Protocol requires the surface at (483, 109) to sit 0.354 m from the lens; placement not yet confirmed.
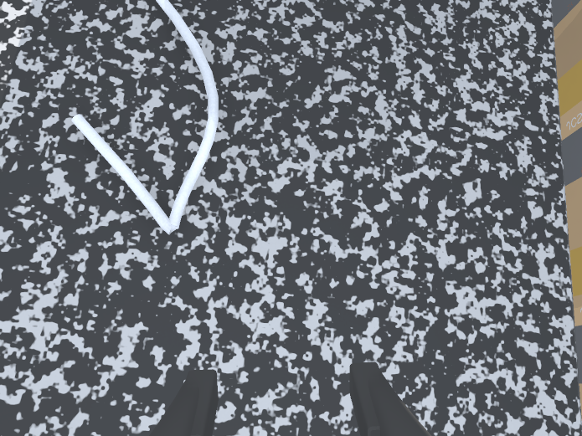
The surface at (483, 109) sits 0.233 m from the camera.
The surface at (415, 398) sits 0.191 m from the camera.
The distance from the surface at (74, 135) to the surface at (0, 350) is 0.079 m.
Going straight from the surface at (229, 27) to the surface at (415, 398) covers 0.163 m.
